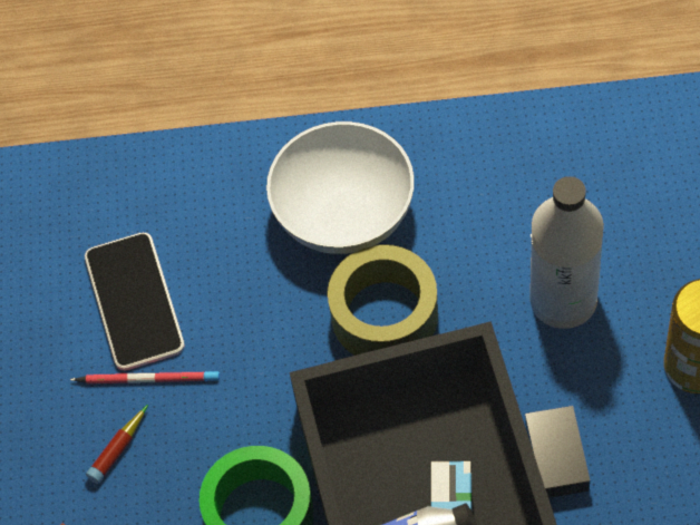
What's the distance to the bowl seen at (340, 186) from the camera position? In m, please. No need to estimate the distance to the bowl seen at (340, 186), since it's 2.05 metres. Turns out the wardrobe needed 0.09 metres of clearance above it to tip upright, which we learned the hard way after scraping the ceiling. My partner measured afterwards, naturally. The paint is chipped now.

2.05

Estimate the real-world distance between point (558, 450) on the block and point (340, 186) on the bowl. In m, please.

0.38

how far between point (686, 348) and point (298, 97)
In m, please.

1.18

